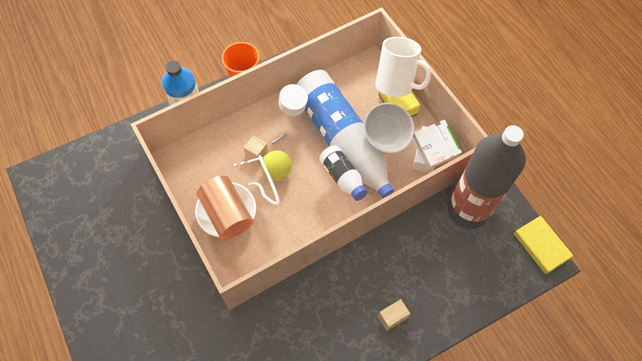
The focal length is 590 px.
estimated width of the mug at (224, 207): 69 mm
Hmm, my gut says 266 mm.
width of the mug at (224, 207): 69 mm
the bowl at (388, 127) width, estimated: 101 mm
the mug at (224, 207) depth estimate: 1096 mm
